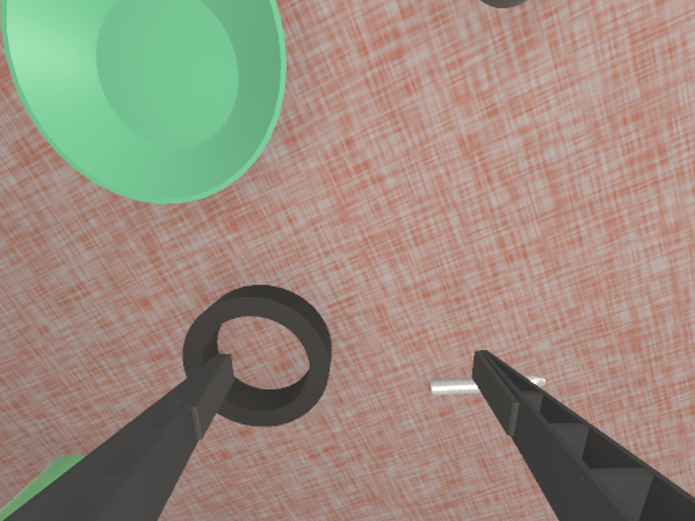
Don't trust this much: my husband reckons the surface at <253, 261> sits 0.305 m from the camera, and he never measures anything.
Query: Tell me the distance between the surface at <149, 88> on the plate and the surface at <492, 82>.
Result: About 0.209 m.
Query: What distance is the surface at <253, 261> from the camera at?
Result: About 0.218 m.
